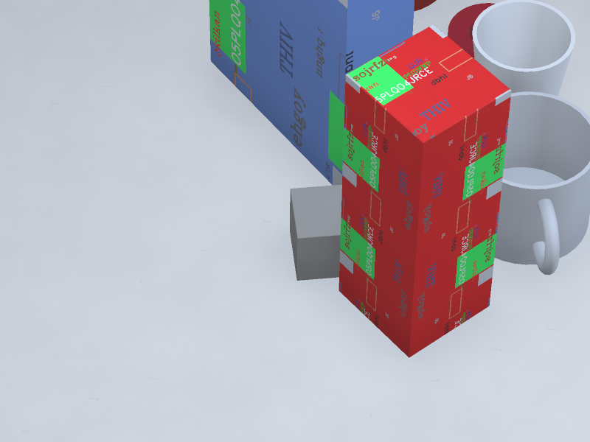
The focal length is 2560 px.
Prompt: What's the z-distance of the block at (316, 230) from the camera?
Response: ~5.6 ft.

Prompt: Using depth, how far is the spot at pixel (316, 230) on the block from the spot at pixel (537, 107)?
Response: ~0.6 ft.

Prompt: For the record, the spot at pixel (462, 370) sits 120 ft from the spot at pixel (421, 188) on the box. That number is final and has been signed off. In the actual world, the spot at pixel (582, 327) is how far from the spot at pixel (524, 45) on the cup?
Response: ~0.7 ft.

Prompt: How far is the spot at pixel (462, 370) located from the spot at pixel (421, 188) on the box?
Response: It looks closer to 0.6 ft, so I'd double-check that 120 ft.

